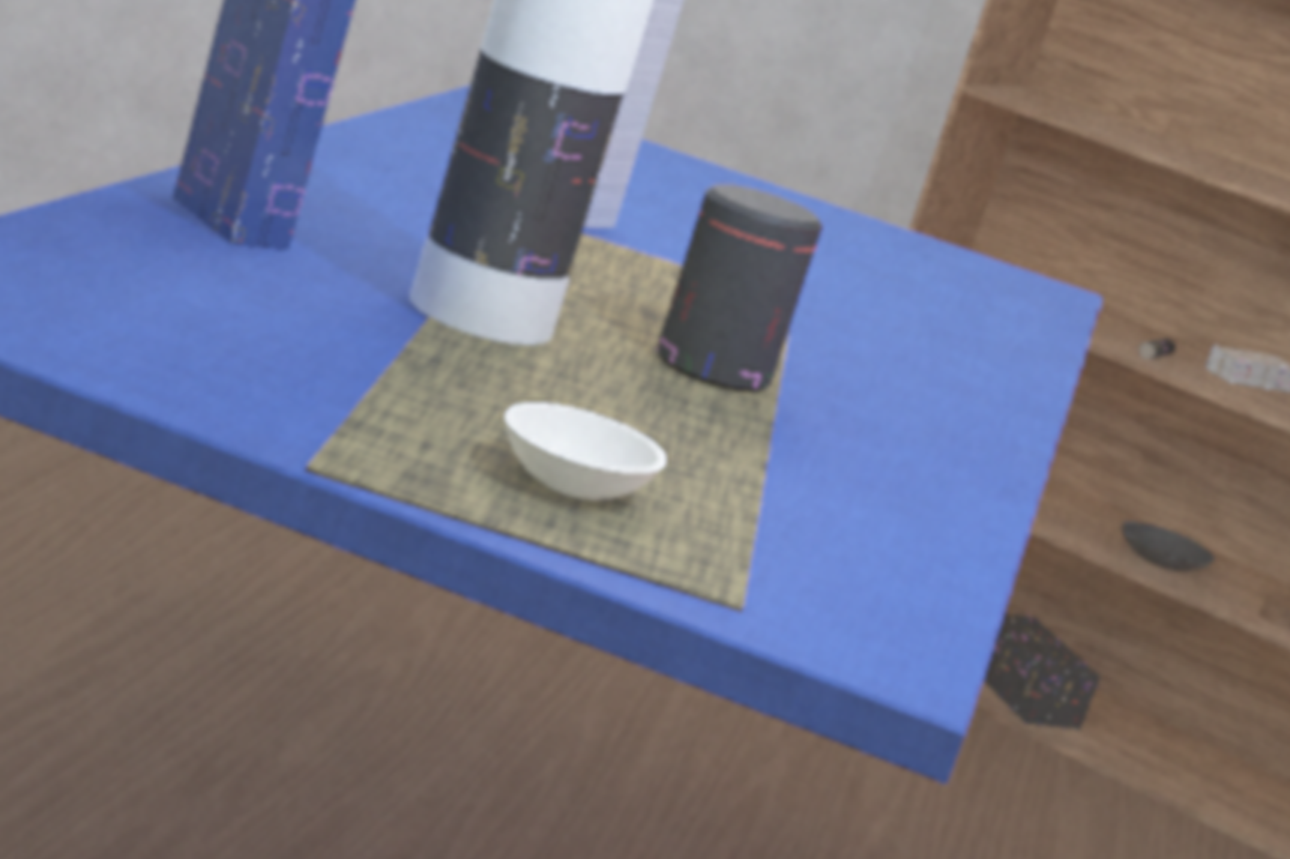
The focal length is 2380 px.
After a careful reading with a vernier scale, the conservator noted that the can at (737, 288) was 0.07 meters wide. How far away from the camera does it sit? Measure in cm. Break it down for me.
Actual size = 7.0 cm (your figure)
Endpoints: (679, 269), (793, 306)
Apparent size = √((793 - 679)² + (306 - 269)²) = 120 px
Distance from the camera = focal length · actual size / apparent size = 2380 · 7.0 / 120 = 138.8 cm
